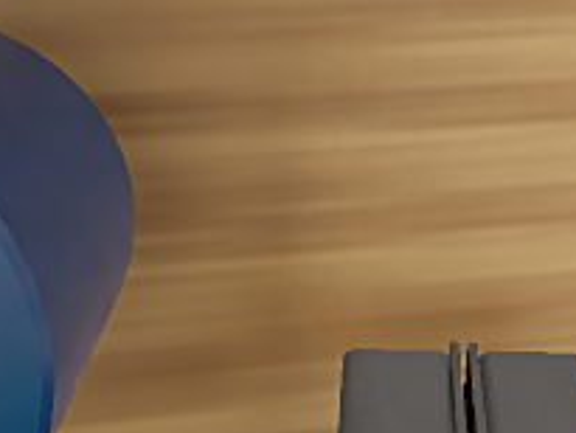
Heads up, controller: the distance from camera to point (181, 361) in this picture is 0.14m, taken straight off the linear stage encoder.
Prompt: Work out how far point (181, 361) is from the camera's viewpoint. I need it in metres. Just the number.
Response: 0.14

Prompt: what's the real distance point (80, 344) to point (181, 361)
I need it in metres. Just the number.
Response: 0.046

